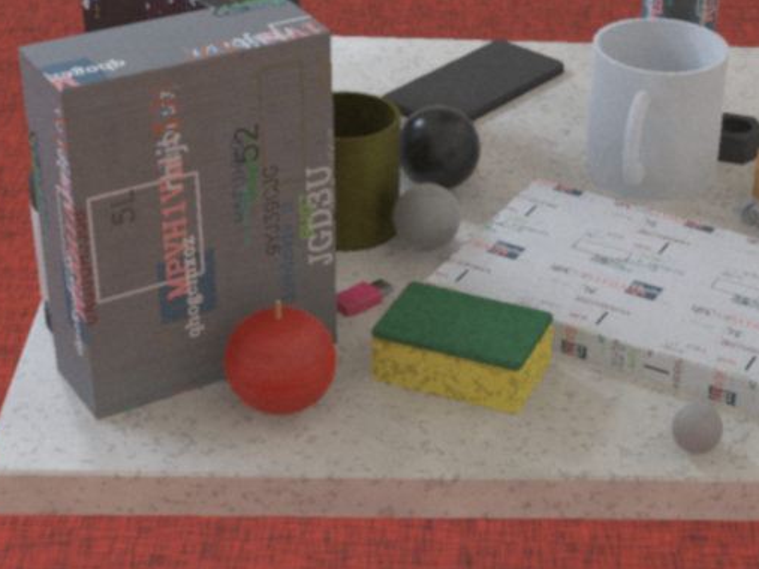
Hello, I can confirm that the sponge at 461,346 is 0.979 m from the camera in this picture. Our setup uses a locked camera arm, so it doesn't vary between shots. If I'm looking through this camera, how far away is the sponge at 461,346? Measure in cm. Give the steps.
Distance from the camera = 97.9 cm (your figure)
No estimate is needed, so the answer is 97.9 cm.
